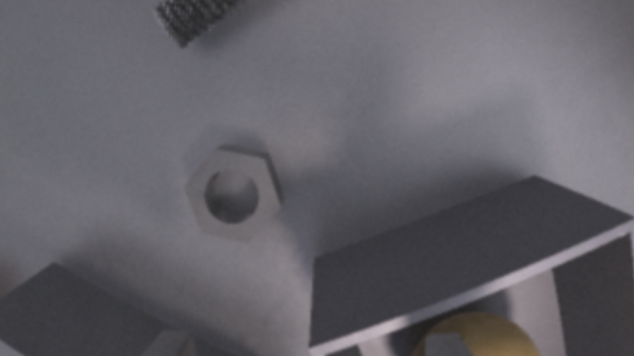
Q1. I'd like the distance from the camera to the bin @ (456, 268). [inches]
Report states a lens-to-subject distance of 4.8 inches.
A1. 4.8 inches

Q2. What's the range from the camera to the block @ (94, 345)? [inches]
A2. 5.9 inches

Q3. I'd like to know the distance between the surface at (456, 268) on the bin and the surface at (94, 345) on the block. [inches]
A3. 5.3 inches

